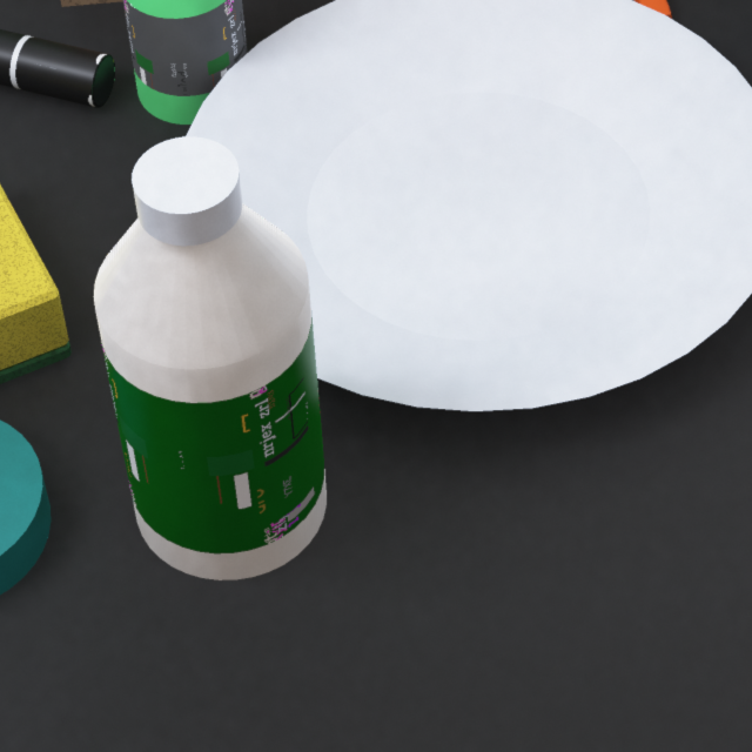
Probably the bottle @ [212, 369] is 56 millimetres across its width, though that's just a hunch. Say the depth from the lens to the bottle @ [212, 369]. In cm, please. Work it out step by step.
True size ≈ 6.1 cm
Opposite edges: (109, 377), (312, 339)
Apparent size = √((312 - 109)² + (377 - 339)²) = 207 px
Focal length ≈ 2240 px
Distance from the camera = focal length · true size / apparent size = 2240 · 6.1 / 207 = 66.0 cm
